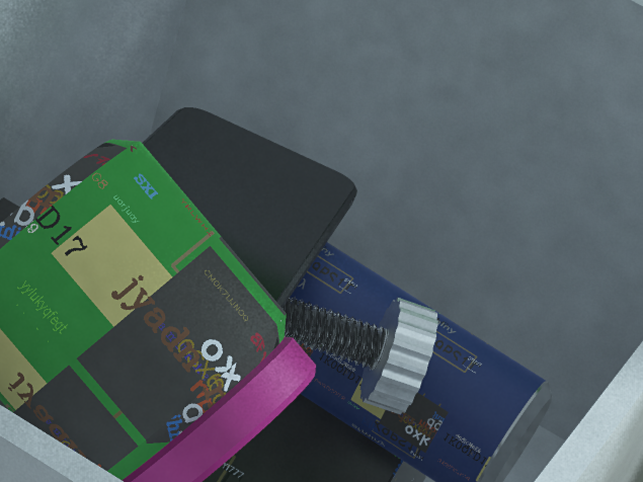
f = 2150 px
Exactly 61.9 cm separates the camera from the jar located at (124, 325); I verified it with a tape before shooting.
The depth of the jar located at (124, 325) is 61.9 cm.
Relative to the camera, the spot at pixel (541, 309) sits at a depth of 96.9 cm.
